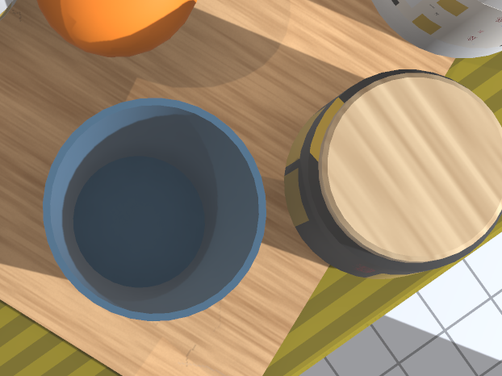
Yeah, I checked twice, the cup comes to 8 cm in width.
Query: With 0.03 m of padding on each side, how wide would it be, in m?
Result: 0.14
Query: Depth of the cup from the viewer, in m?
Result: 1.18
